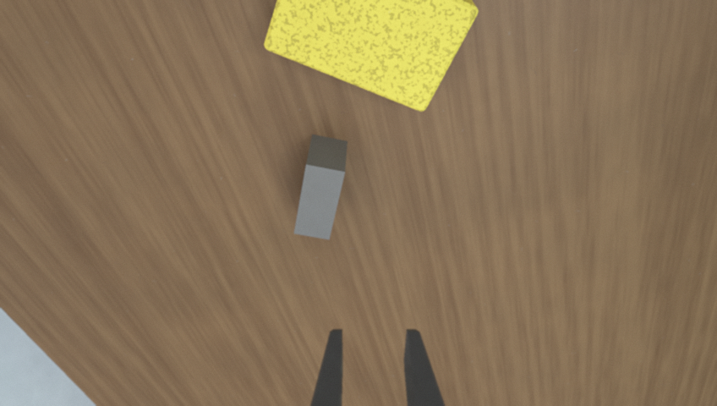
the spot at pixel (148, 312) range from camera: 48 cm
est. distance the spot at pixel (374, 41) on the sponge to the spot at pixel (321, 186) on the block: 10.4 cm
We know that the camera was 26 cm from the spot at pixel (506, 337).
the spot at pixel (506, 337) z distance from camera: 26 cm
